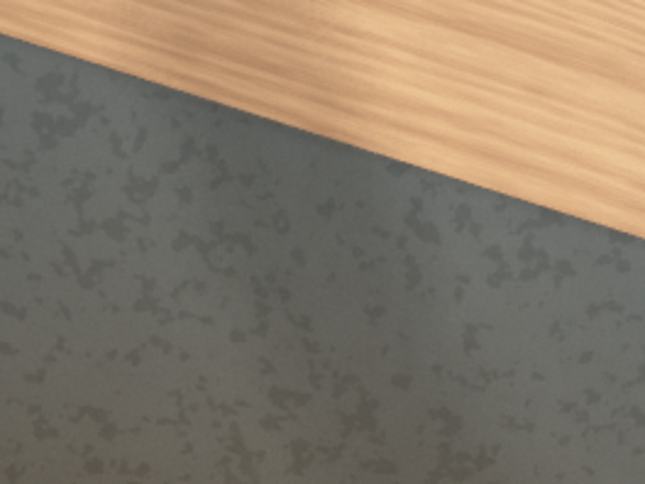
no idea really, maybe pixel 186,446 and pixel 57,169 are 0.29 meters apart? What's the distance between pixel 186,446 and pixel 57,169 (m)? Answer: 0.136 meters.
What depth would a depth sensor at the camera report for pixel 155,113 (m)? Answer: 0.377 meters.
